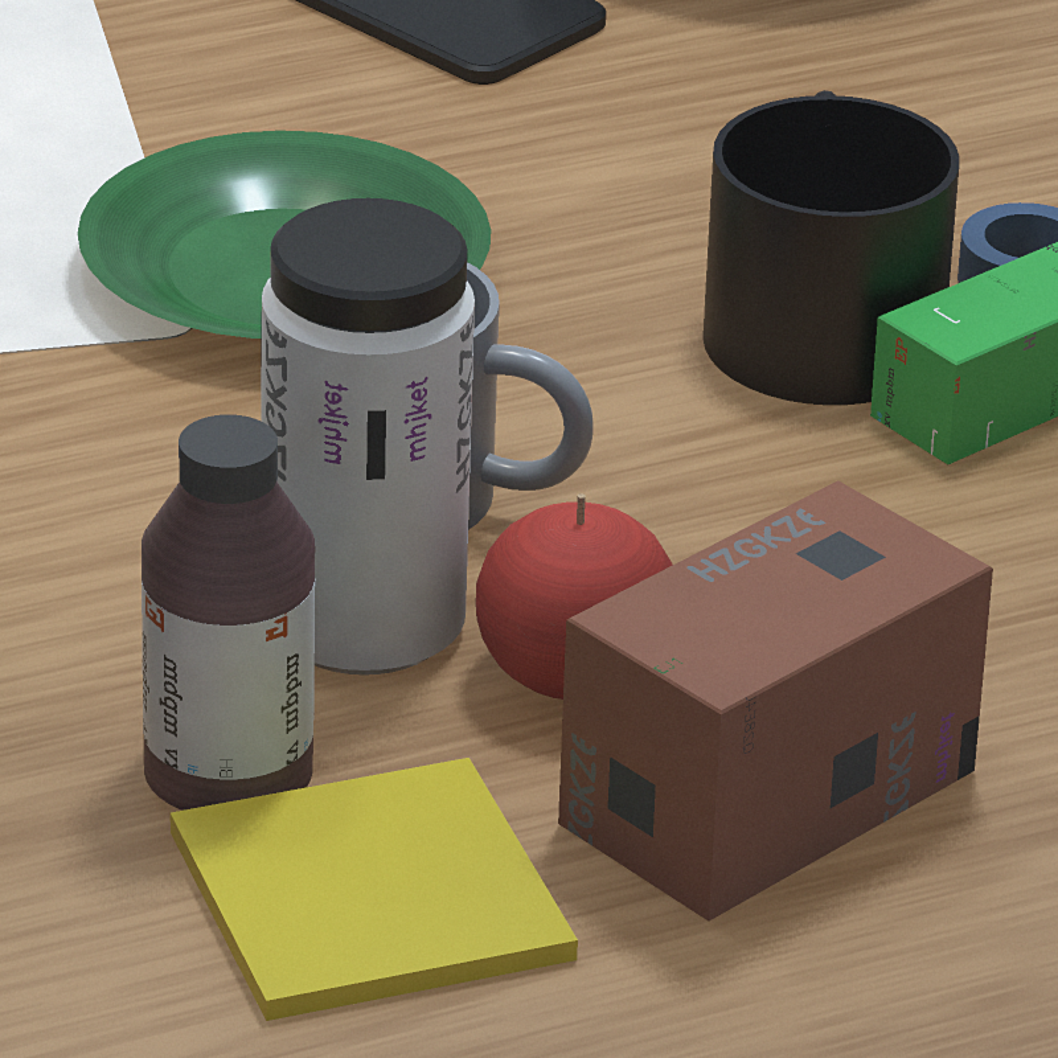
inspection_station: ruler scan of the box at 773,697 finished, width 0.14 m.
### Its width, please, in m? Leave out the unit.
0.14

